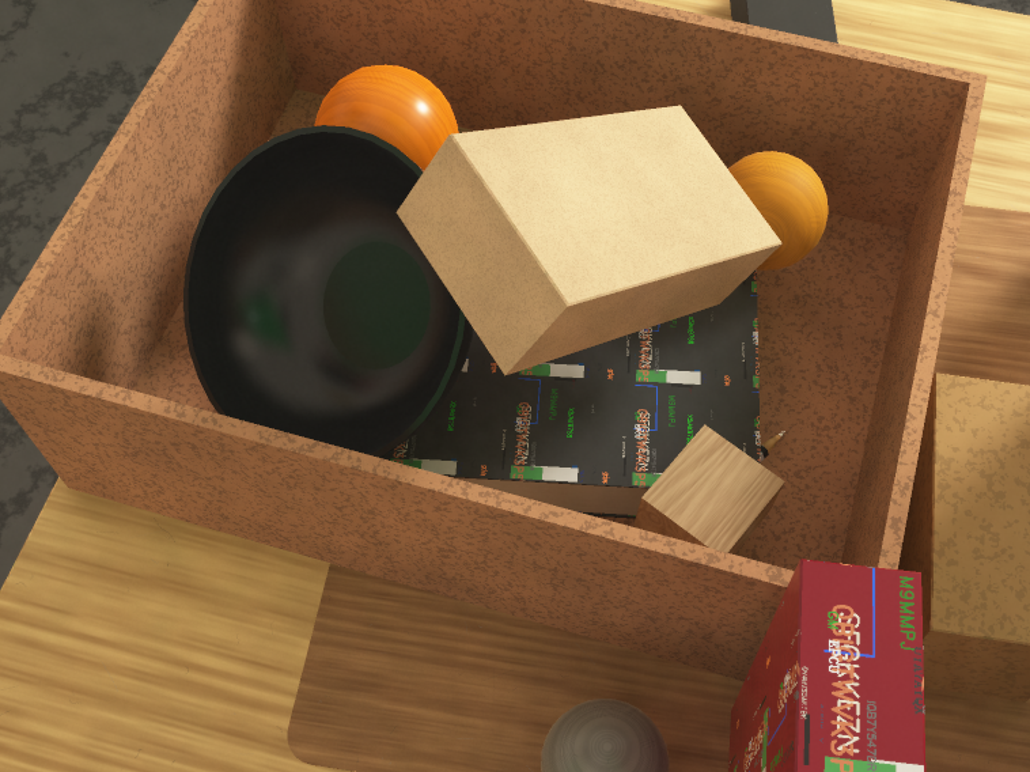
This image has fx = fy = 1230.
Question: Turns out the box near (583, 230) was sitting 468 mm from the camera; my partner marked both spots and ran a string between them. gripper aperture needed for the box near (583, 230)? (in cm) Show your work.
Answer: Depth = 46.8 cm, as given
Endpoints: (553, 121), (625, 335)
Size in pixels = √((625 − 553)² + (335 − 121)²) = 226 px
True size = depth × size in pixels / focal length = 46.8 × 226 / 1230 = 8.6 cm
